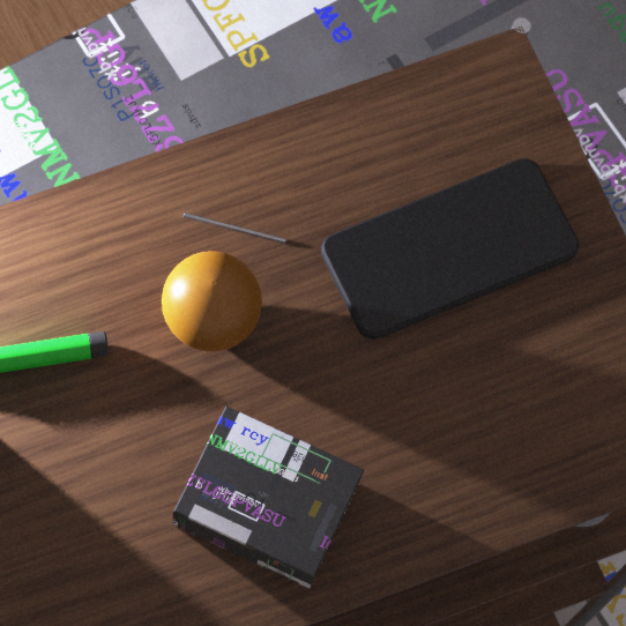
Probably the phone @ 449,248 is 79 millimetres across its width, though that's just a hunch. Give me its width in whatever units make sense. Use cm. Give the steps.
Depth ~ 121.2 cm
Edge pixels: (428, 195), (471, 299)
Apparent size = sqrt((471 - 428)**2 + (299 - 195)**2) = 113 px
Focal length ~ 2080 px
True size = depth * apparent size / focal length = 121.2 * 113 / 2080 = 6.6 cm
